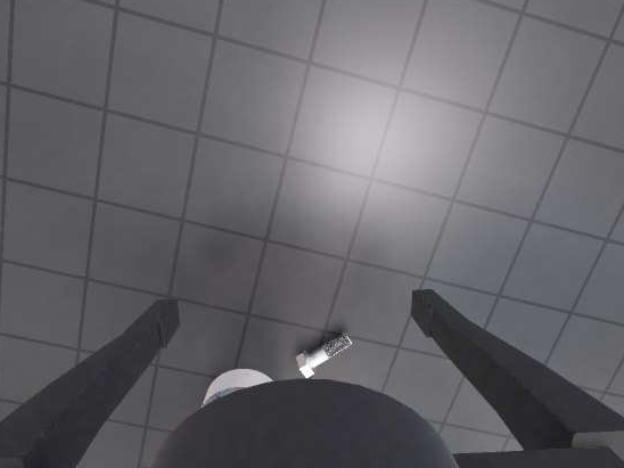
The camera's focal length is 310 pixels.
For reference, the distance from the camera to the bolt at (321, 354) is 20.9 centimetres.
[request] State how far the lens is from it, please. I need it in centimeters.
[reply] 20.9 centimetres
